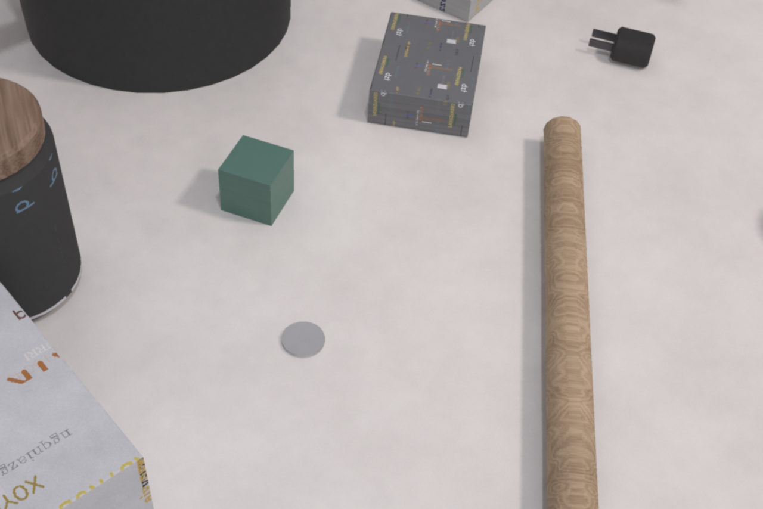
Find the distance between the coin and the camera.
Around 592 mm.
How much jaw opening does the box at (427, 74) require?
Around 68 mm.
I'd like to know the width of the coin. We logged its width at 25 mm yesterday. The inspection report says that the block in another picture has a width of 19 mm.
25 mm.
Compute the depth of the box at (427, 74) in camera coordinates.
Around 740 mm.
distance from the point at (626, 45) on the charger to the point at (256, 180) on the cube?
Around 318 mm.
